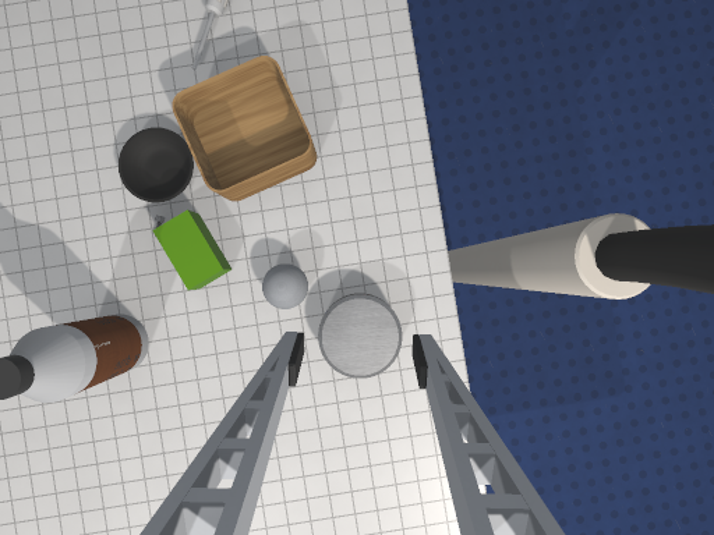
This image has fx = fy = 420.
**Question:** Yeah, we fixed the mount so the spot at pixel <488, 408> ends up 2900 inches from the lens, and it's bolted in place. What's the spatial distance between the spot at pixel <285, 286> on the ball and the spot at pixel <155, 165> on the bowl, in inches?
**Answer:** 7.9 inches.

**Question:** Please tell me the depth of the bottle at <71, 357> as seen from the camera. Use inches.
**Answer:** 13.5 inches.

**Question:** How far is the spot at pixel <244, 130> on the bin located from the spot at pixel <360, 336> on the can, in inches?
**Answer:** 10 inches.

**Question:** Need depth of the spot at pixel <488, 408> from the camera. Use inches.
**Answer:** Roughly 53.7 inches. The 2900 inches figure must have the wrong number or unit.

